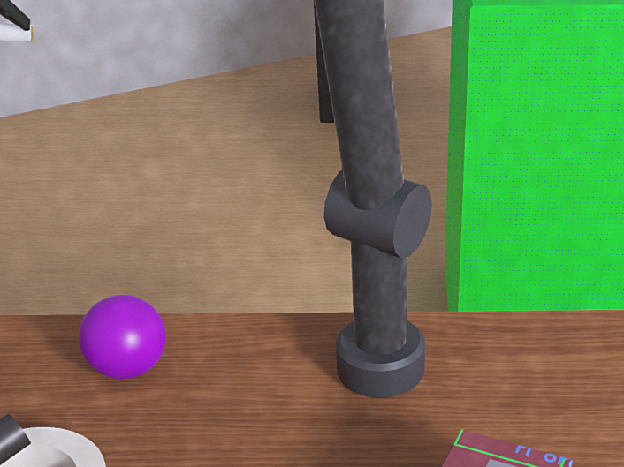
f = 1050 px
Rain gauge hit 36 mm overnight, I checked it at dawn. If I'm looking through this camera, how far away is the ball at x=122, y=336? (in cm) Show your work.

Physical size ≈ 6.4 cm
Edges: (79, 336), (164, 336)
Size in the image = 164 - 79 = 85 px
Distance = focal length · physical size / size in the image = 1050 · 6.4 / 85 = 79.1 cm
